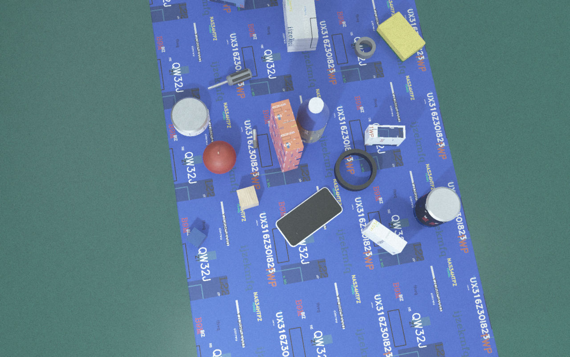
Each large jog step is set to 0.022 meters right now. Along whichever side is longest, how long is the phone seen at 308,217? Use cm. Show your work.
Distance ≈ 128.2 cm
Edges: (283, 235), (334, 197)
Span in pixels = √((334 − 283)² + (235 − 197)²) = 64 px
Focal length ≈ 570 px
Actual span = distance × span in pixels / focal length = 128.2 × 64 / 570 = 14.4 cm
